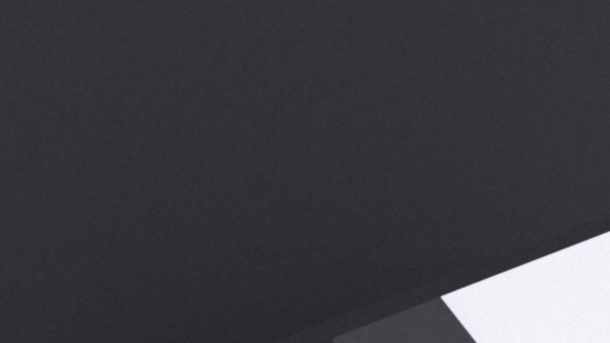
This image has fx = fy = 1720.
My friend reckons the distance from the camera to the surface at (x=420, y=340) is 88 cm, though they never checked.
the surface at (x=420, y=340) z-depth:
71.7 cm.
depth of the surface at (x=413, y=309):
73 cm.
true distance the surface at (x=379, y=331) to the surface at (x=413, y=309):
2 cm.
